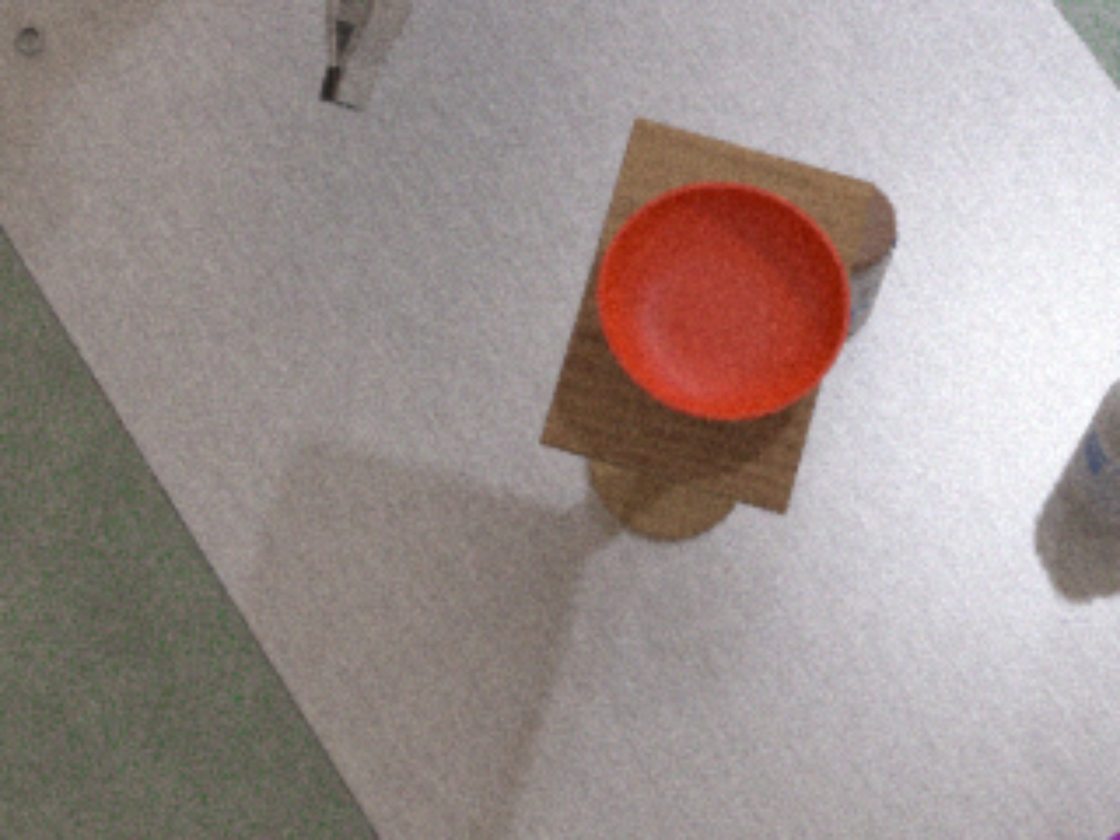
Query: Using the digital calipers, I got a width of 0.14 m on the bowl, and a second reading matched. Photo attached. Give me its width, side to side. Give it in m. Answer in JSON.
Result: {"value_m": 0.14}
